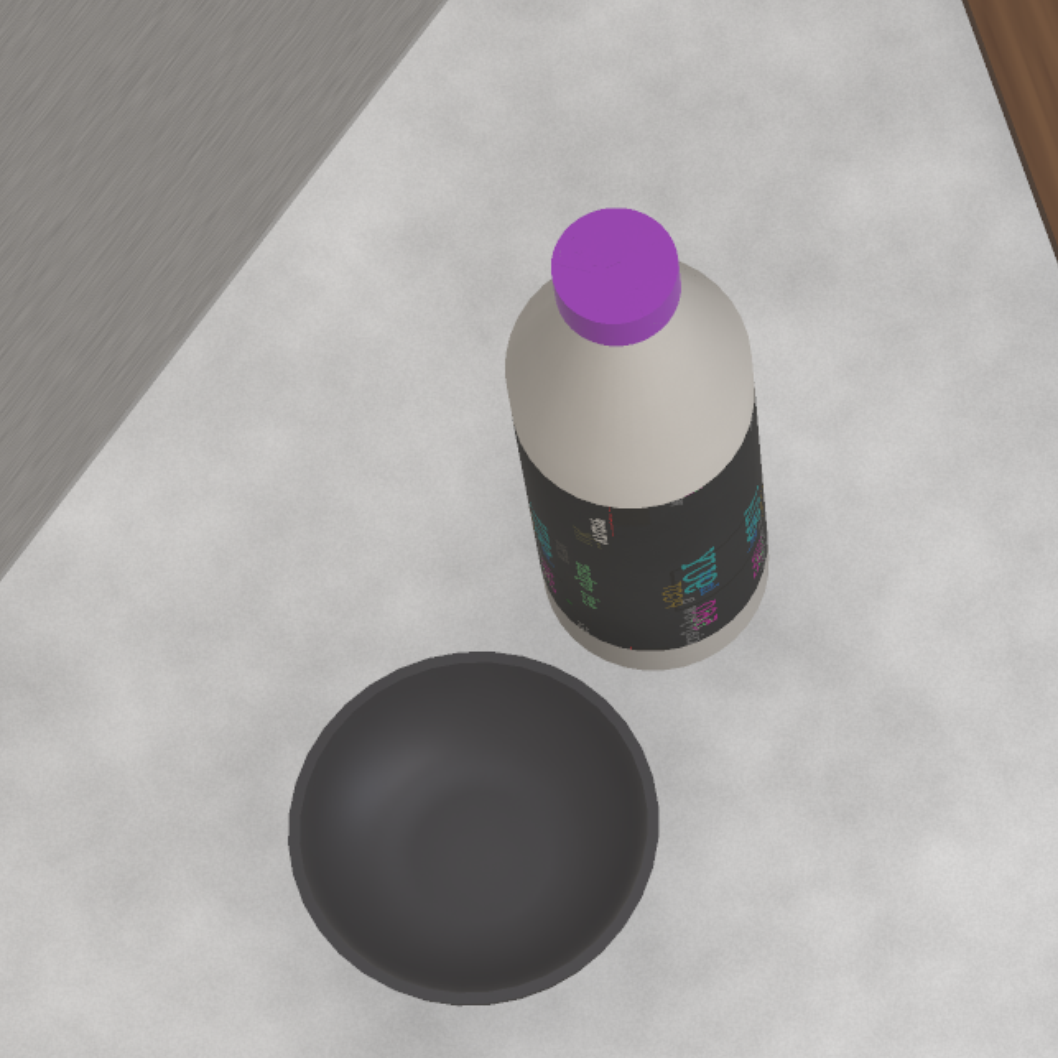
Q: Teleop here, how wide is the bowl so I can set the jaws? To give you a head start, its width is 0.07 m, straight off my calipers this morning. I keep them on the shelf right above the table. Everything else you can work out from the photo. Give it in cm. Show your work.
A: Real size ≈ 7.0 cm (given)
No estimate is needed, so the answer is 7.0 cm.
